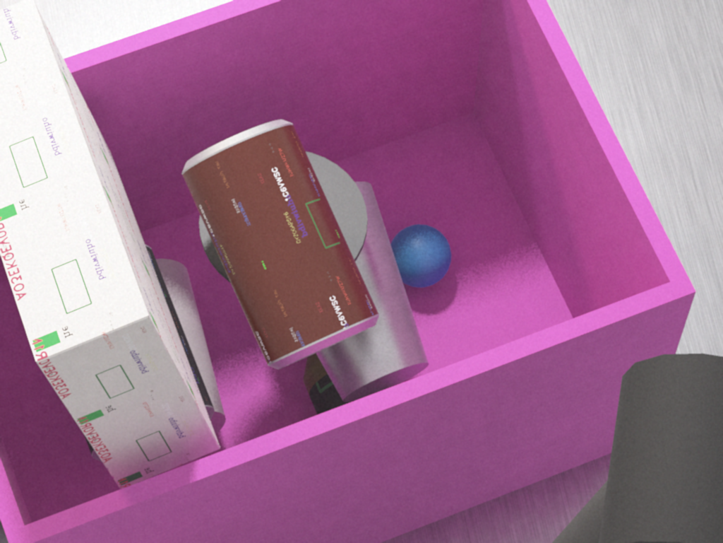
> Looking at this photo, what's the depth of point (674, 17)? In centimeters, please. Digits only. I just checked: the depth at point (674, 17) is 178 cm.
178
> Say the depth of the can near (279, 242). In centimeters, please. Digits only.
139
